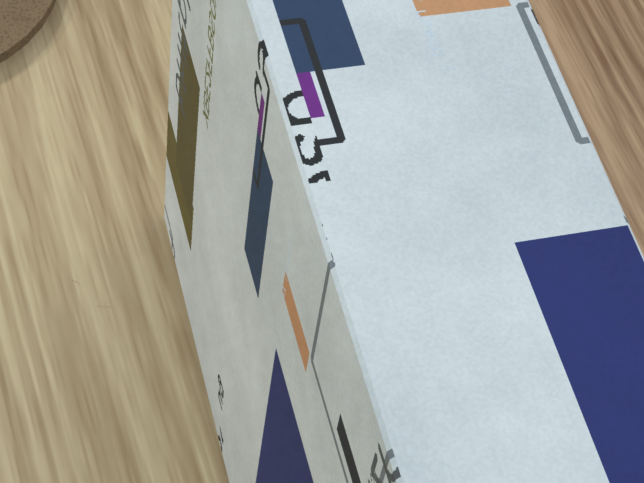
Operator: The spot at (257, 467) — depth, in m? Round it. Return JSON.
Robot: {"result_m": 0.38}
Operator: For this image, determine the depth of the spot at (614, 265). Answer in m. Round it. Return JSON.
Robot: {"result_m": 0.28}
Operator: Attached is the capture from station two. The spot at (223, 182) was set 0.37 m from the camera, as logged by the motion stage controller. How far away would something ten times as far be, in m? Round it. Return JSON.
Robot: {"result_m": 3.7}
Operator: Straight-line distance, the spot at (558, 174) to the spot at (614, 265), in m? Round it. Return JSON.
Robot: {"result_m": 0.02}
